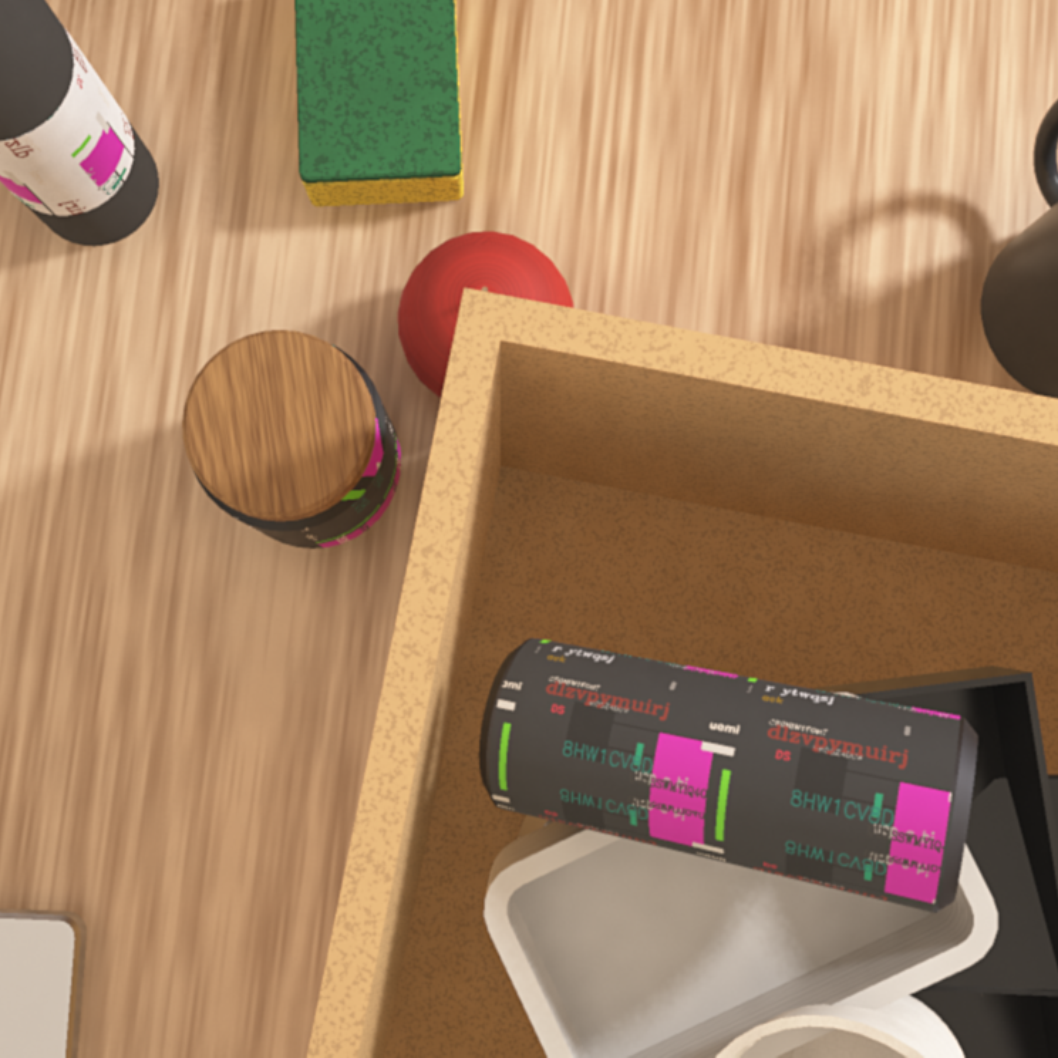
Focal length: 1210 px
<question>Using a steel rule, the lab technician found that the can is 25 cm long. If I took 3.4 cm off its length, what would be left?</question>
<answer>That would be 21.6 cm.</answer>
